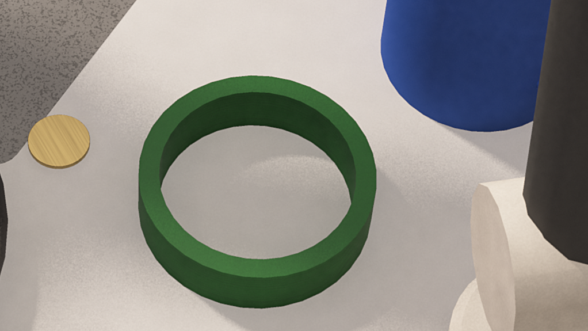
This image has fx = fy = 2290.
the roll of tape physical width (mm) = 91
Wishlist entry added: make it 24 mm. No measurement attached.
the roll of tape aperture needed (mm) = 91
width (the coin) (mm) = 25
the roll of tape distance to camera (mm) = 911
